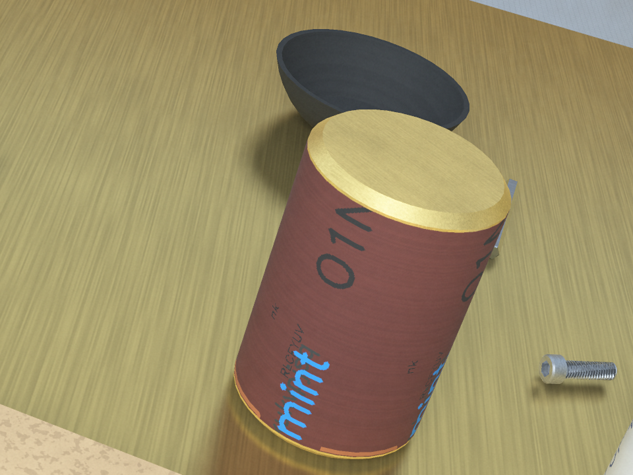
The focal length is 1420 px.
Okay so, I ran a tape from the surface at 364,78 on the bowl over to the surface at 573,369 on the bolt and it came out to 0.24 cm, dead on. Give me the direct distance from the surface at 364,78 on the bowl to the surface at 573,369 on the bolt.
Roughly 0.239 metres. The 0.24 cm figure must have the wrong number or unit.
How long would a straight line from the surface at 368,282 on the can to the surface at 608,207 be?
~0.314 metres
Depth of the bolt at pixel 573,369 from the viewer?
~0.598 metres
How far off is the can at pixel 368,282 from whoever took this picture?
~0.474 metres
